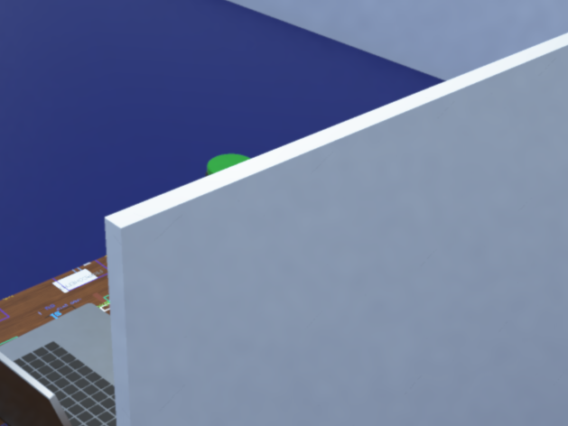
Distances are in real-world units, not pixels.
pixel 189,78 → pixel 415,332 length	3314 mm
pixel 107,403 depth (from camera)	1423 mm
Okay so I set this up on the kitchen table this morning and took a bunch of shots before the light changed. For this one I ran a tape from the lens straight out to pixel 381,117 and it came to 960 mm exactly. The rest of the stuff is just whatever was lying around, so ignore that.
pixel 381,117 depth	960 mm
